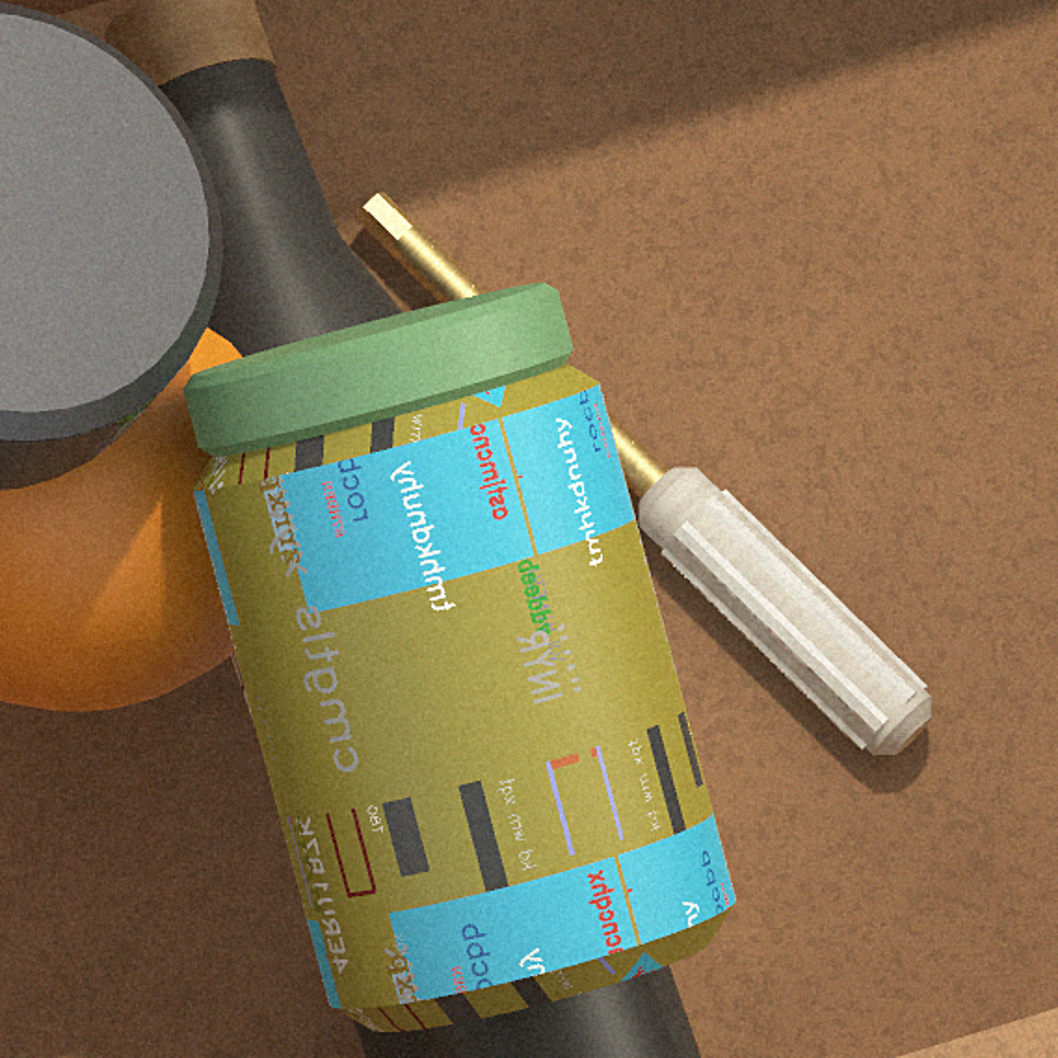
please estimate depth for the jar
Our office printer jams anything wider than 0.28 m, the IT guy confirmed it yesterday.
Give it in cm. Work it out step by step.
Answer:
Physical size: about 7.5 cm
Edges: (254, 716), (658, 609)
Apparent size = sqrt((658 - 254)^2 + (716 - 609)^2) = 418 px
Focal length: about 8540 px
Distance = focal length * physical size / apparent size = 8540 * 7.5 / 418 = 153.2 cm
